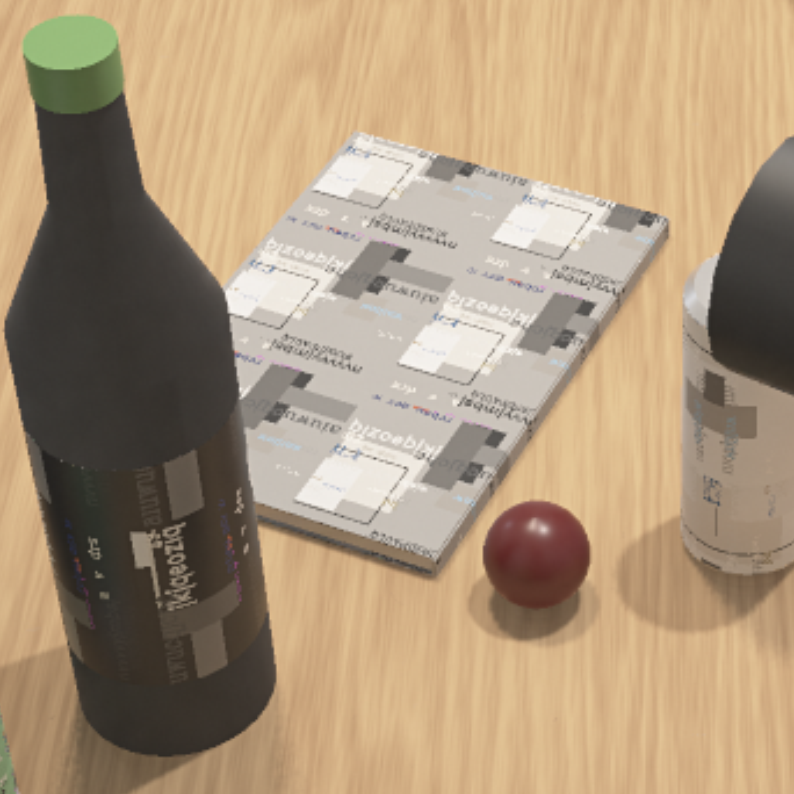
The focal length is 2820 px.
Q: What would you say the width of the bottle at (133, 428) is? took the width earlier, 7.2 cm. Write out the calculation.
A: Real size ≈ 7.2 cm (given)
So the width is 7.2 cm.
